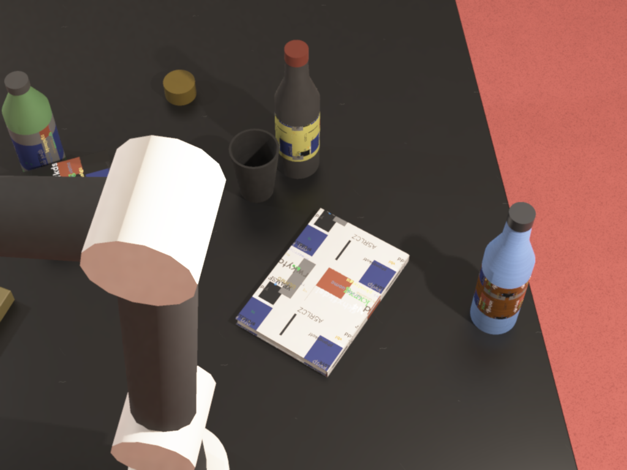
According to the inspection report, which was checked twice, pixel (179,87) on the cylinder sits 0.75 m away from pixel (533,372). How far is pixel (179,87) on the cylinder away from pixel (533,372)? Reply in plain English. The answer is 0.75 m.
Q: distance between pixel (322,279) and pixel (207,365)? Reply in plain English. Straight line: 0.22 m.
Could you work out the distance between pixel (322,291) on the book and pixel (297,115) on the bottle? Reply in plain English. It comes to 0.27 m.
